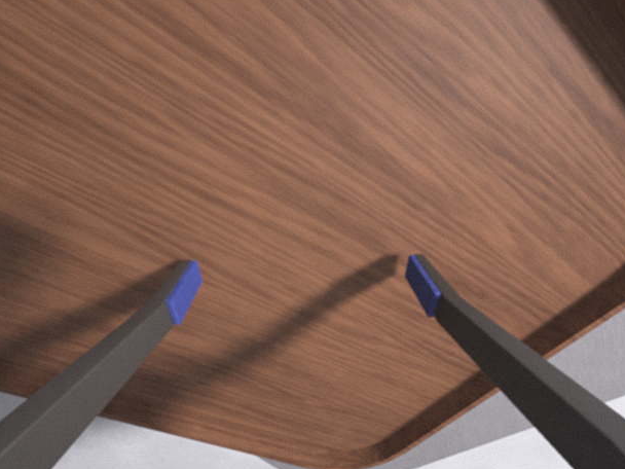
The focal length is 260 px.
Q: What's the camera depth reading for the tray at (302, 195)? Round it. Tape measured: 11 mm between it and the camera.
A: 11 mm can't be right. It looks like about 11cm.
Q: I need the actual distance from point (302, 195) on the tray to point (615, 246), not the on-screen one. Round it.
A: around 16cm
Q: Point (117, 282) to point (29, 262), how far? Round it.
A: around 4cm
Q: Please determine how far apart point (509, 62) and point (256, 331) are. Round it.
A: around 16cm
